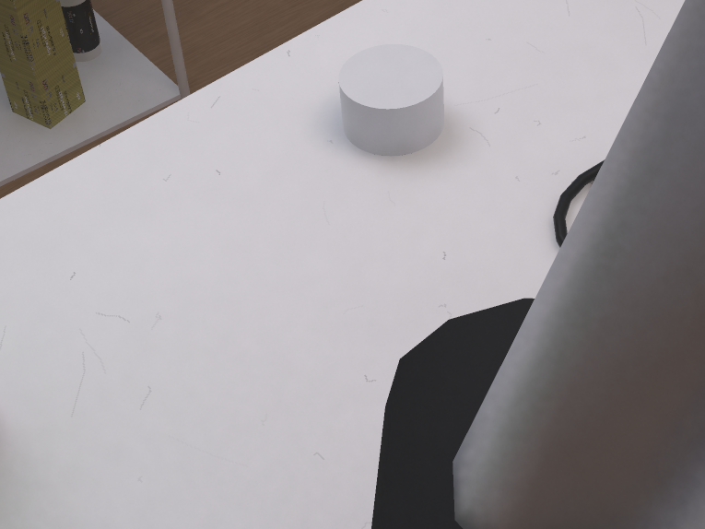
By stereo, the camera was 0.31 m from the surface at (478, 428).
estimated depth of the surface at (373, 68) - 0.64 m
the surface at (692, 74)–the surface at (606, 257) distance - 0.042 m
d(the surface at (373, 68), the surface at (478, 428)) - 0.354 m
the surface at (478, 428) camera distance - 0.31 m
